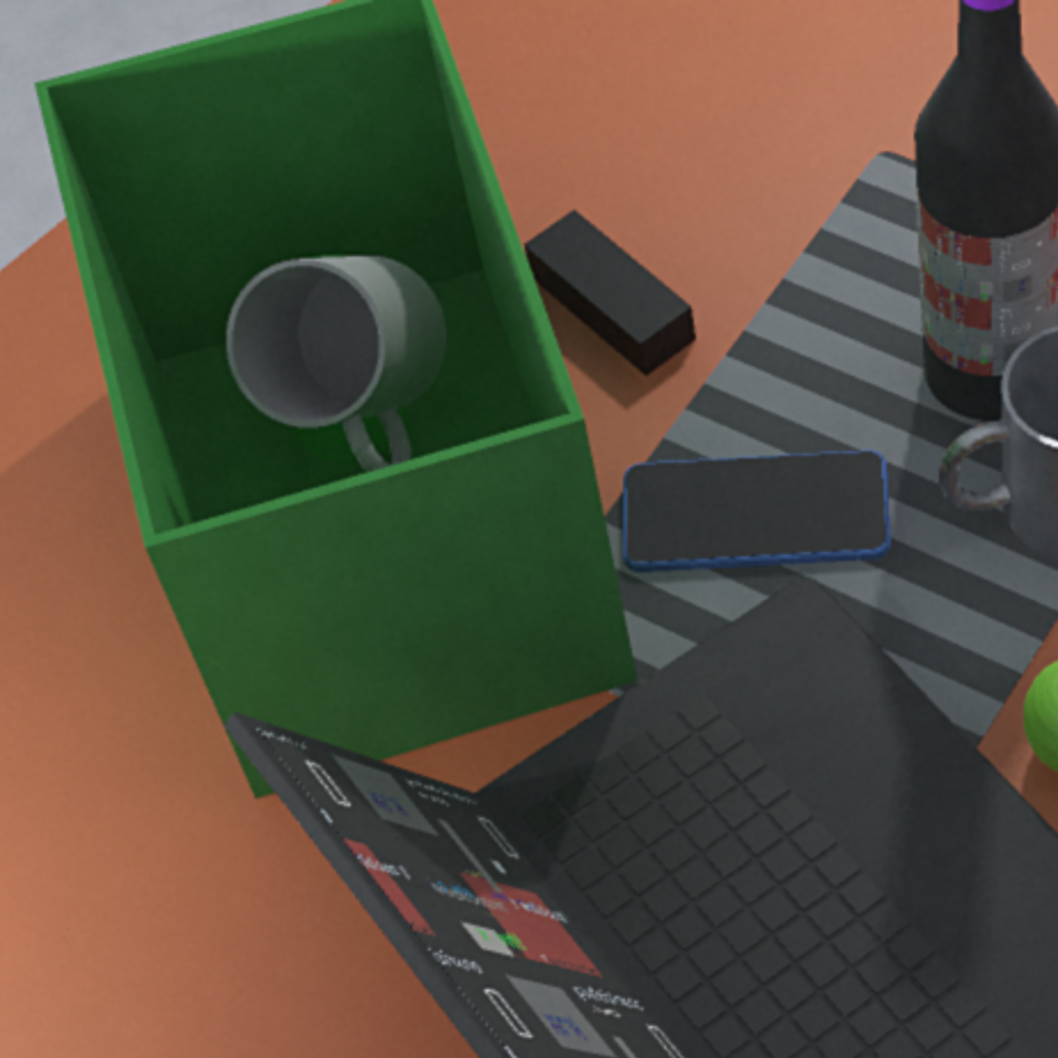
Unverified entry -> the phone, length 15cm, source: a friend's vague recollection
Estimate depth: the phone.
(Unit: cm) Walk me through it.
Real size ≈ 13.9 cm
Edges: (624, 518), (886, 504)
Apparent size = sqrt((886 - 624)^2 + (518 - 504)^2) = 262 px
Focal length ≈ 2830 px
Distance = focal length * real size / apparent size = 2830 * 13.9 / 262 = 150.1 cm
